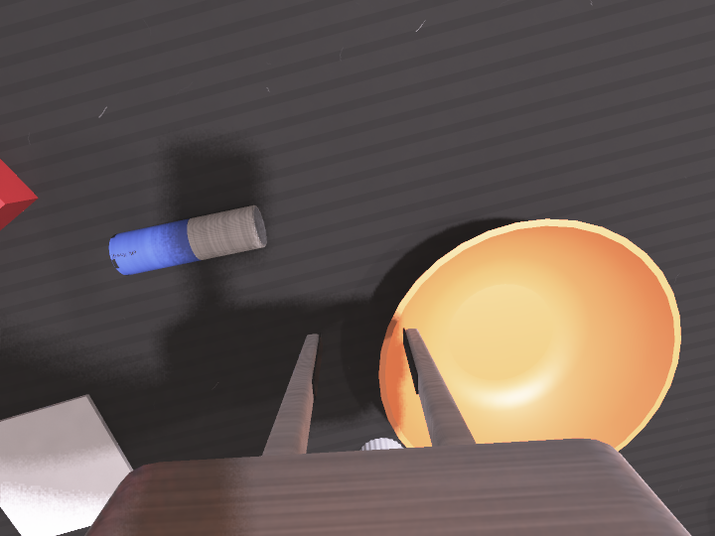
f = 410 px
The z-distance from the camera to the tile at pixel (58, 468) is 24.7 centimetres.
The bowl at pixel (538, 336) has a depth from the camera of 23.1 centimetres.
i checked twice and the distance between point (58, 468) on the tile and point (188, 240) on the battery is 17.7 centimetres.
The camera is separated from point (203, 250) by 19.3 centimetres.
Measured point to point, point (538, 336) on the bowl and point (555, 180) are 8.7 centimetres apart.
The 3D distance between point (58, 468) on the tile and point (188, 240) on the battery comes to 17.7 centimetres.
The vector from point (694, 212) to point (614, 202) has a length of 4.5 centimetres.
